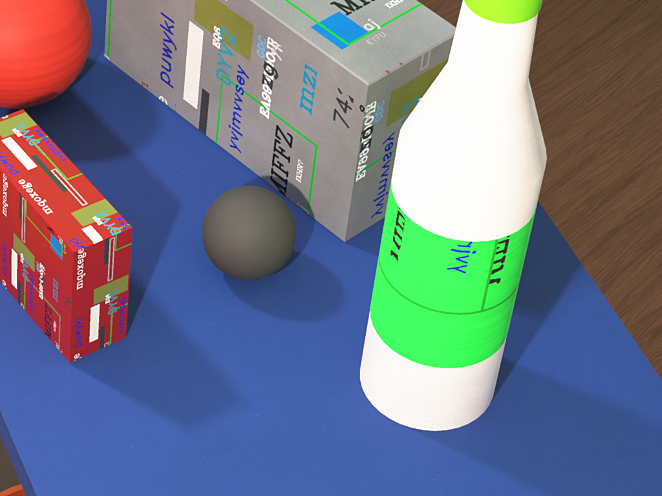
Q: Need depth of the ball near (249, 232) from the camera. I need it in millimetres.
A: 1020 mm
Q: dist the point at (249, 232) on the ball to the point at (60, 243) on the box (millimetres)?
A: 96 mm
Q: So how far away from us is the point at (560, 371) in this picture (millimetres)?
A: 1030 mm
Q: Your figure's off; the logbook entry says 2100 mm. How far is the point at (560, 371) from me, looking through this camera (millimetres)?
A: 2100 mm
